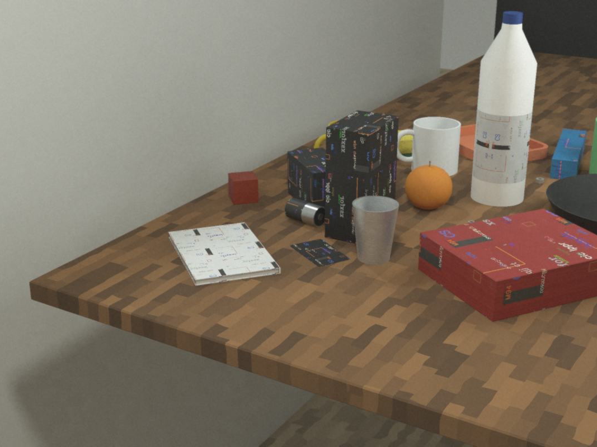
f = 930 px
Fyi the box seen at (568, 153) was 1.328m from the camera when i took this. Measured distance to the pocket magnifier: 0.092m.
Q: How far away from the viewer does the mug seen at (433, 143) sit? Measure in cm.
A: 130.6 cm
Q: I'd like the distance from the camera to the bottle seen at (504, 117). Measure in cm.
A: 117.3 cm
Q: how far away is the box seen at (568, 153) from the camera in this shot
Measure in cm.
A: 132.8 cm
